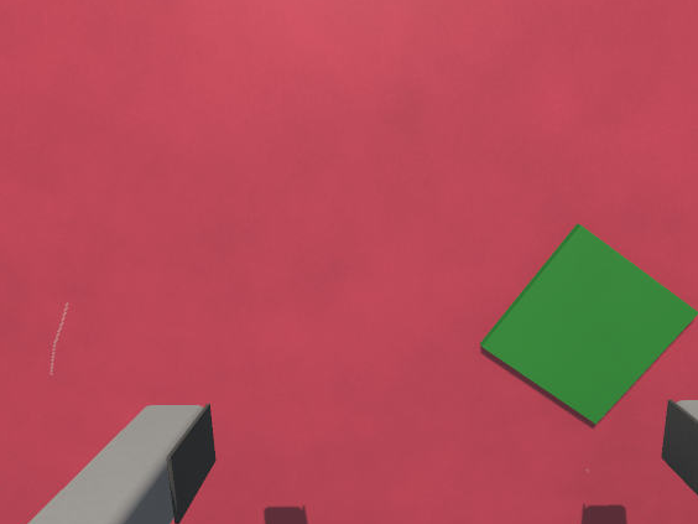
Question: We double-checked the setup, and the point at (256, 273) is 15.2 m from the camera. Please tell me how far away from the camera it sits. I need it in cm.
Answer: Roughly 15.2 centimetres. The 15.2 m figure must have the wrong number or unit.

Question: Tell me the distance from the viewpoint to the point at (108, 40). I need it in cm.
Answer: 13.9 centimetres.

